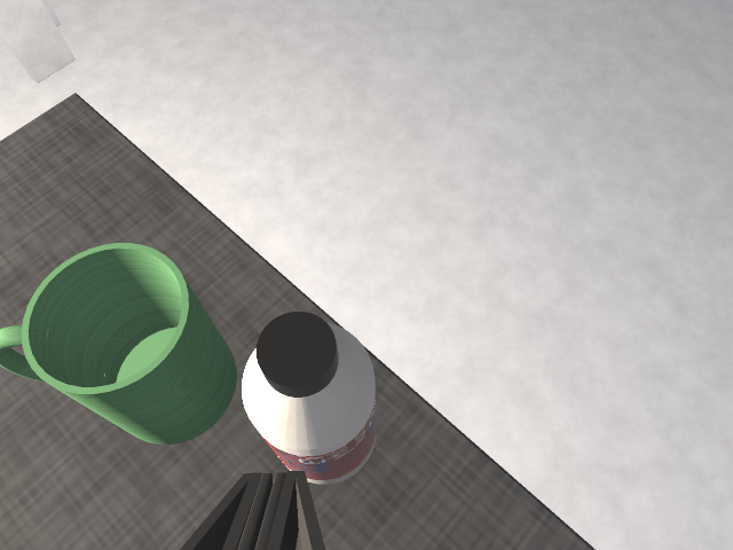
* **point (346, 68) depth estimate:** 1668 mm
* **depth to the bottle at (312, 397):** 225 mm
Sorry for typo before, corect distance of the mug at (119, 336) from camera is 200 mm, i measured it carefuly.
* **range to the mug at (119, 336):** 200 mm
